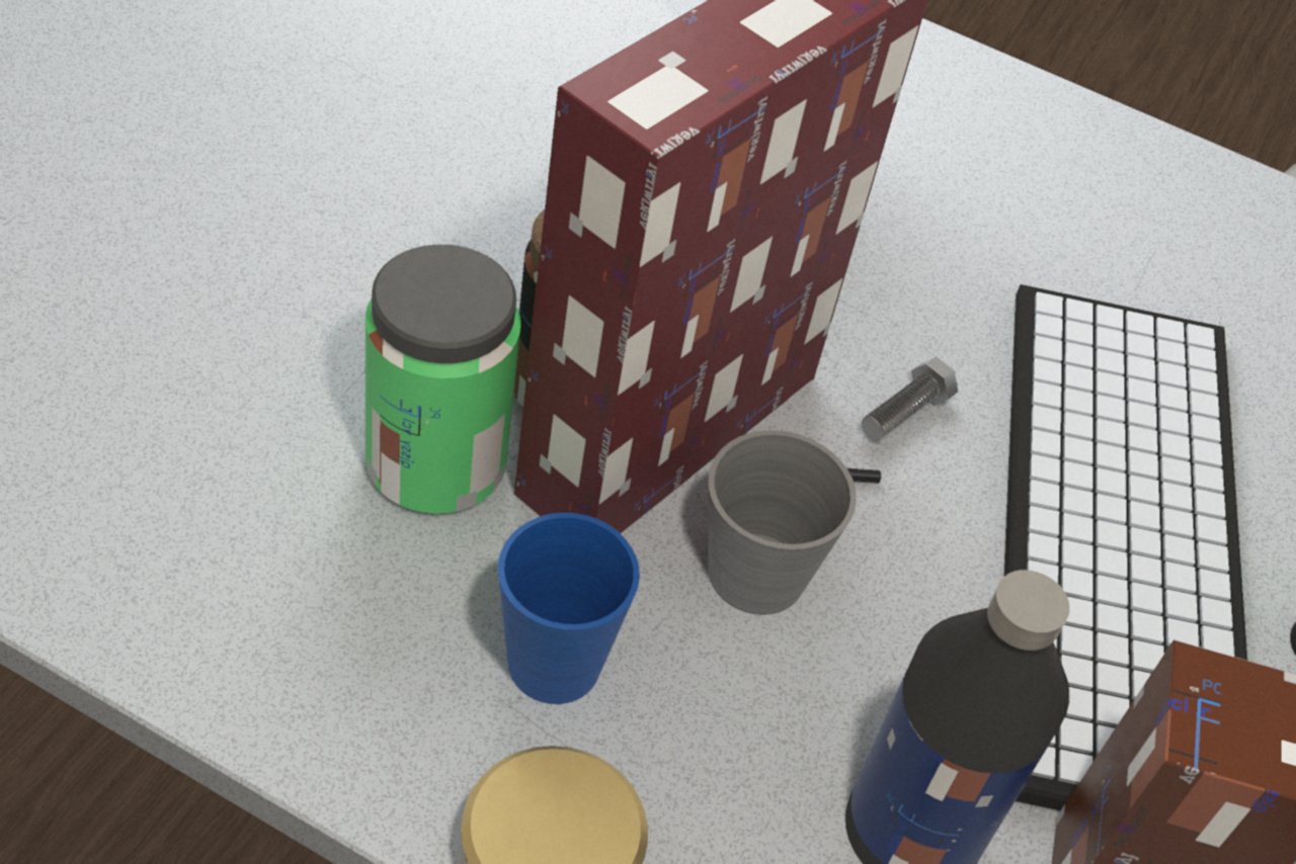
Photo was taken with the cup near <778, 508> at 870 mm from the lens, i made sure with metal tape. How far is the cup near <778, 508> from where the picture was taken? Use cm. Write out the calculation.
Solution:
Depth ≈ 87.0 cm (given)
Answer: 87.0 cm
